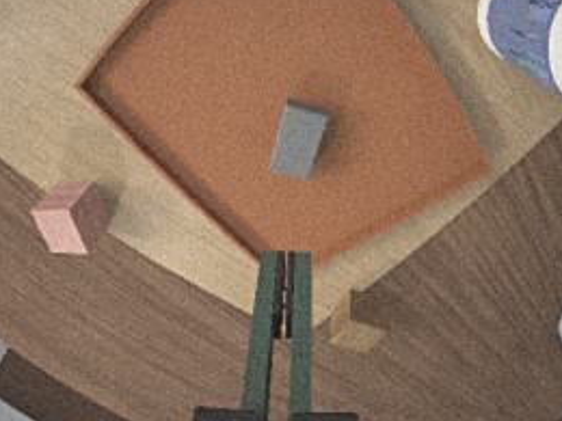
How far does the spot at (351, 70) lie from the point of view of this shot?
21 centimetres
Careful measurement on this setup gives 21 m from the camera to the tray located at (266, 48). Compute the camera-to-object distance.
Roughly 21 centimetres. The 21 m figure must have the wrong number or unit.
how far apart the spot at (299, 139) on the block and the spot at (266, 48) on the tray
6 centimetres
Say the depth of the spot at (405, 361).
38 centimetres
